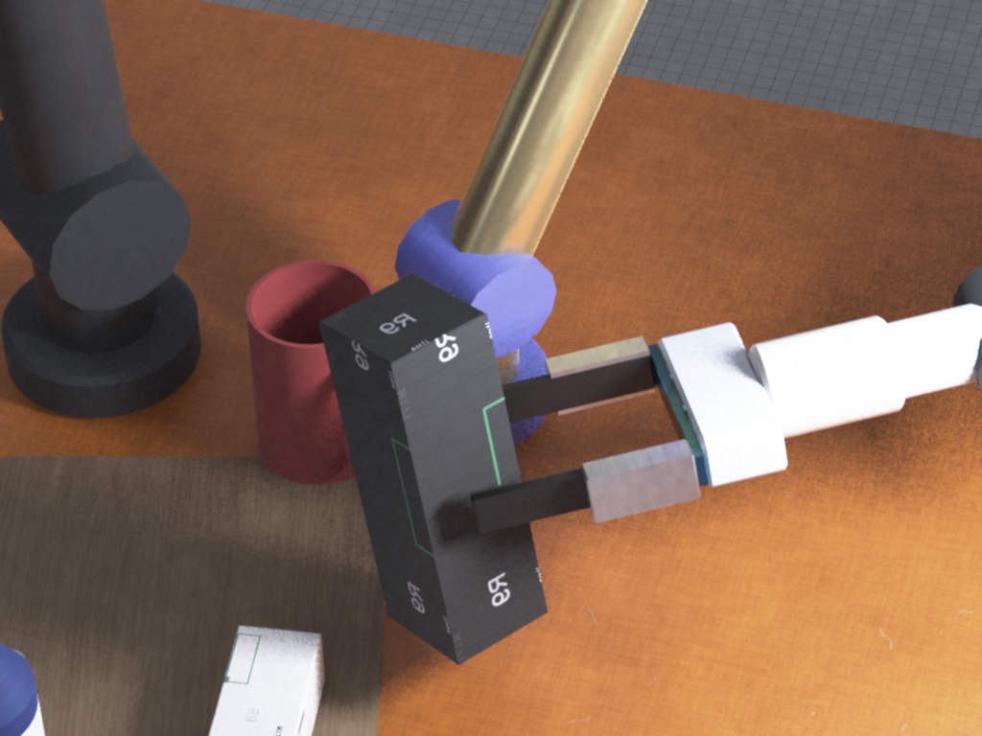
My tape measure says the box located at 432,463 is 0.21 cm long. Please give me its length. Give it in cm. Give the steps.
0.21 cm can't be right, so I'll go by the picture.
Depth ≈ 168.4 cm
Edges: (394, 283), (481, 650)
Size in the image = √((481 − 394)² + (650 − 283)²) = 377 px
Focal length ≈ 3100 px
Actual size = depth × size in the image ÷ focal length = 168.4 × 377 ÷ 3100 = 20.5 cm
